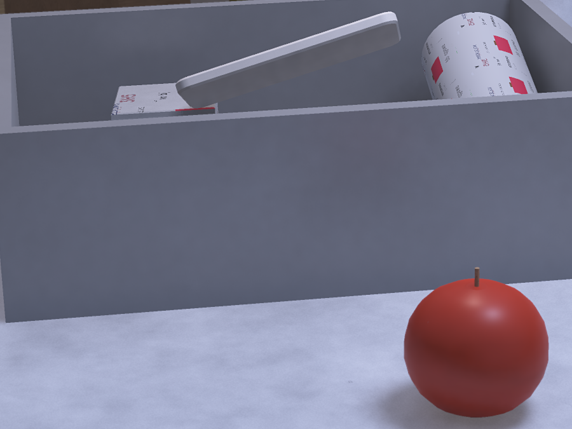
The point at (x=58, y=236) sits 43 inches from the camera.
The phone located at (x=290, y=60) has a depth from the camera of 47 inches.
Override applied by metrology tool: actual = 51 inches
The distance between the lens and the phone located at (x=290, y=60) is 51 inches.
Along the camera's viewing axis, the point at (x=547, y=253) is 50 inches out.
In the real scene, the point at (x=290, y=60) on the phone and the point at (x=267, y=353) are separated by 9 inches, point to point.
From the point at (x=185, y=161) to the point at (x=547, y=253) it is 10 inches.
